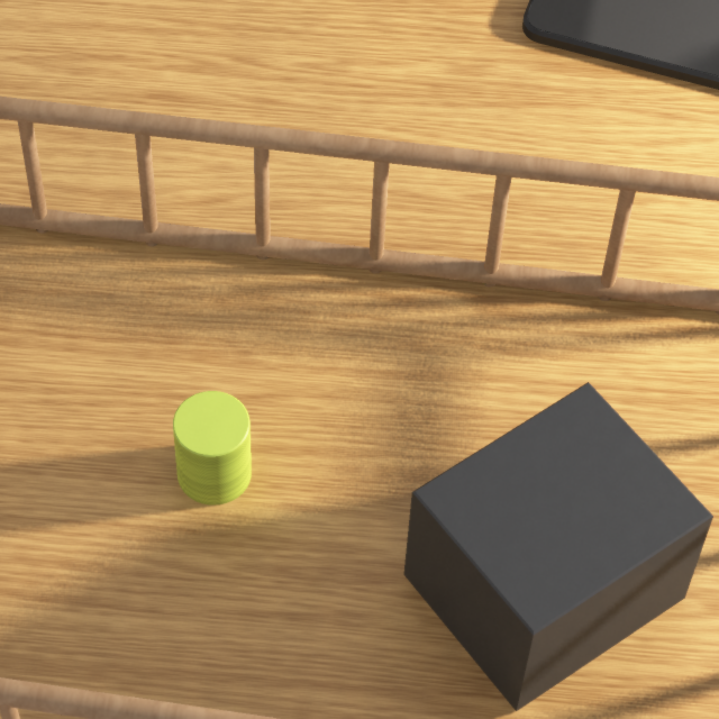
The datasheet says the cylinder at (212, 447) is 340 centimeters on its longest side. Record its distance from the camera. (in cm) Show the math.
340 centimeters can't be right, so I'll go by the picture.
True span: about 4.6 cm
Endpoints: (210, 391), (213, 504)
Span in the image = sqrt((213 - 210)^2 + (504 - 391)^2) = 113 px
Focal length: about 2110 px
Depth = focal length * true span / span in the image = 2110 * 4.6 / 113 = 85.9 cm
